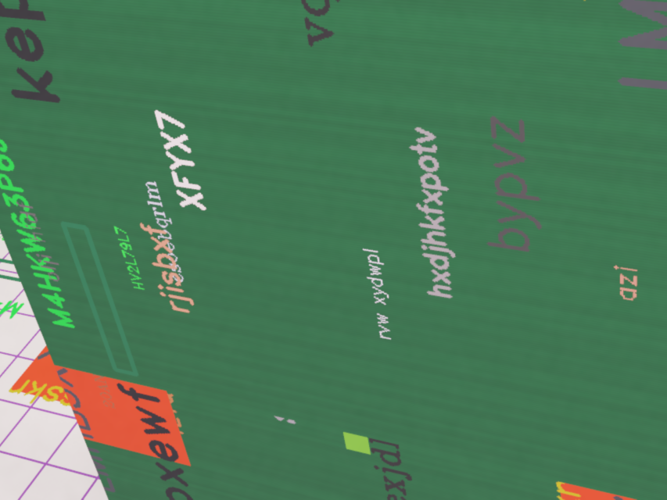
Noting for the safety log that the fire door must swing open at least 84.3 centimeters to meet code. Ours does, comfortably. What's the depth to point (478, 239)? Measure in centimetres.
25.6cm.

